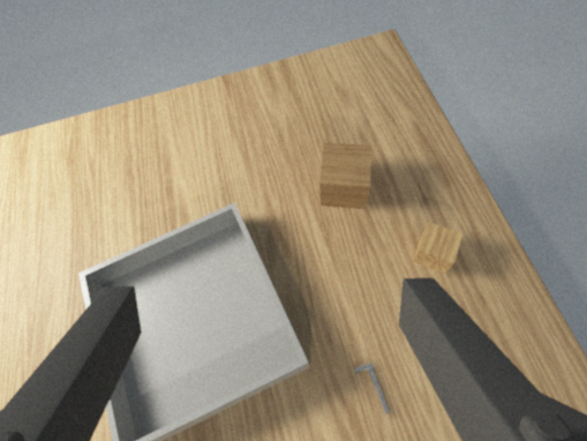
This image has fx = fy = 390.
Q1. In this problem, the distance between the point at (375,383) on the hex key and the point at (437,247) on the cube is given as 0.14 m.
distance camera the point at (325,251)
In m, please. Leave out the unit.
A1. 0.43

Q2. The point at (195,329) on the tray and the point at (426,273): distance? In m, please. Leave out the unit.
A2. 0.24

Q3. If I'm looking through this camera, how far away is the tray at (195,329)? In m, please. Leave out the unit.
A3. 0.4

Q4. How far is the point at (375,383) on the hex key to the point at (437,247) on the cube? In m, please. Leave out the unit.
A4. 0.14

